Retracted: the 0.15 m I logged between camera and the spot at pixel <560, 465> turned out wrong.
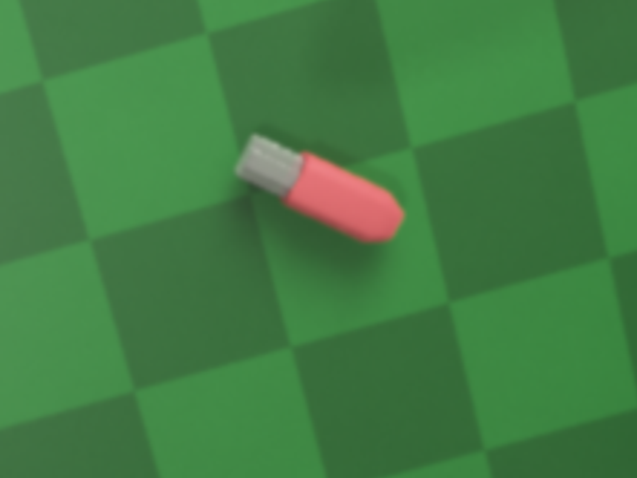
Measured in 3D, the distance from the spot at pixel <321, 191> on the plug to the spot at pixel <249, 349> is 0.054 m.
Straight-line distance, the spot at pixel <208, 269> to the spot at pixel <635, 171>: 0.124 m.
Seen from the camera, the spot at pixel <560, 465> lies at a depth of 0.384 m.
